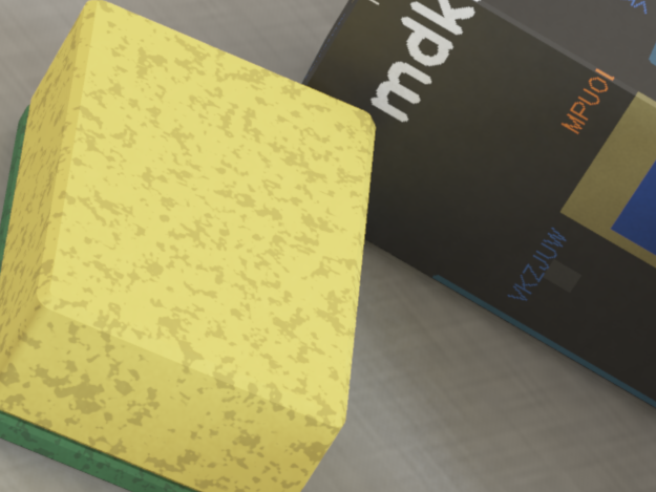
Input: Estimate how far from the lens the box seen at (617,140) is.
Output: 1.34 meters
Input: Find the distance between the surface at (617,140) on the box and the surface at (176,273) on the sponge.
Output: 0.12 meters
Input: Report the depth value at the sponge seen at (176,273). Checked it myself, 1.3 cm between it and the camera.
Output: About 1.27 meters, going by the photo. Is 1.3 cm a typo?
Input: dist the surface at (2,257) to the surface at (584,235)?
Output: 0.14 meters
